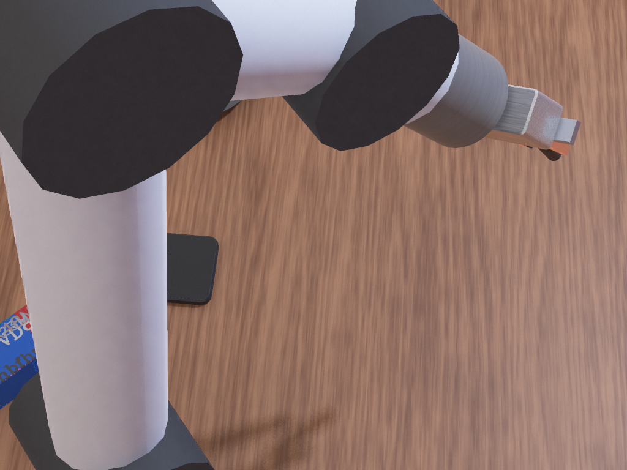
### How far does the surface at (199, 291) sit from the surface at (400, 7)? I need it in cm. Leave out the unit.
50.2

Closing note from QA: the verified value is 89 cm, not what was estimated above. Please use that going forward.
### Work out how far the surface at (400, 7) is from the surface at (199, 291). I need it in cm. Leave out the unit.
89

